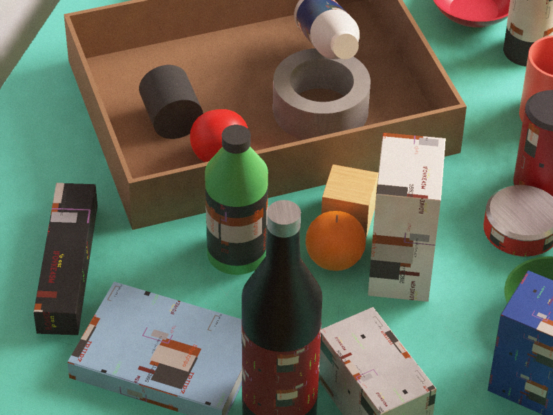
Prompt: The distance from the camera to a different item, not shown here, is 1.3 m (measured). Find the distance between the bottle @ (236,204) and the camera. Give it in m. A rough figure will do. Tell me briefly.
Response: Depth: 1.8 m.

